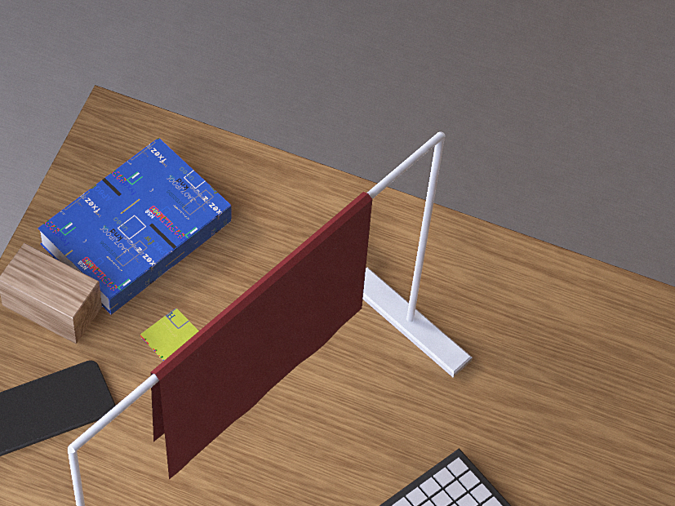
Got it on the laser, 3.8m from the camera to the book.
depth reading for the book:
3.8m
